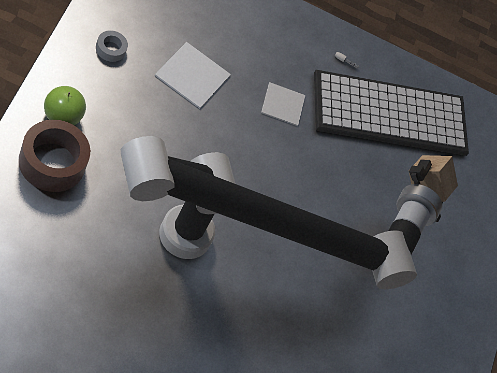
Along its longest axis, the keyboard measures 30 cm.
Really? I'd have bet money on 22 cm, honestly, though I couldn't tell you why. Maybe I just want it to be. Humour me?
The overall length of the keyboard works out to 30 cm.
